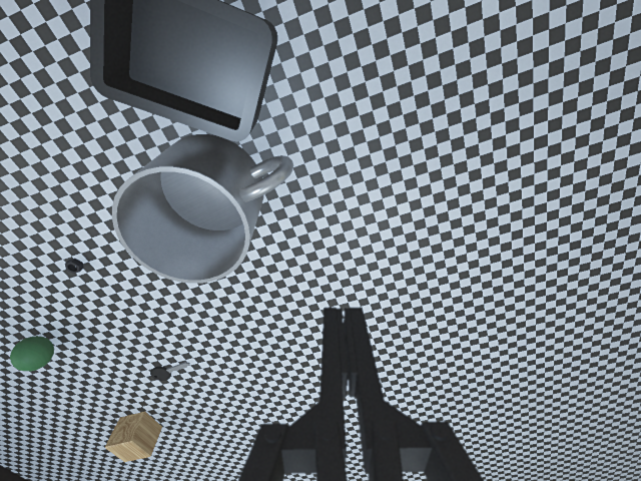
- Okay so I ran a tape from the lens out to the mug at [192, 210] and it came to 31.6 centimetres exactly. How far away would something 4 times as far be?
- 126.4 centimetres
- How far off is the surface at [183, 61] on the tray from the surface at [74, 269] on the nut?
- 24.9 centimetres
